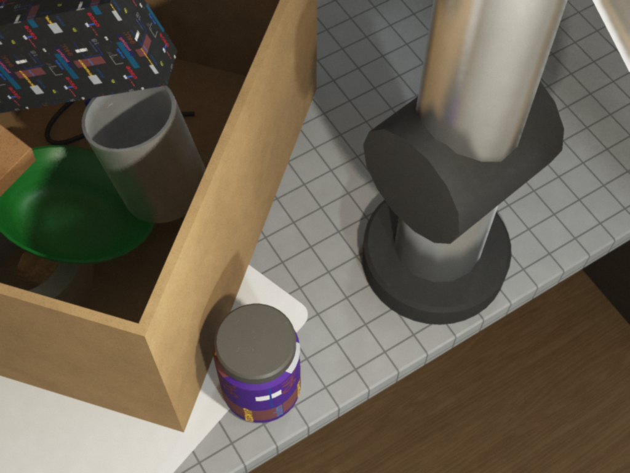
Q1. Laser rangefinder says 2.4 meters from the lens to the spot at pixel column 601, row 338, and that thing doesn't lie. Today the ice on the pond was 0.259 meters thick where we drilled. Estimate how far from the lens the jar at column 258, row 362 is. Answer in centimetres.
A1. 95.5 cm

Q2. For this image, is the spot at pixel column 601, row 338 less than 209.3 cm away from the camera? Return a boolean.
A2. false

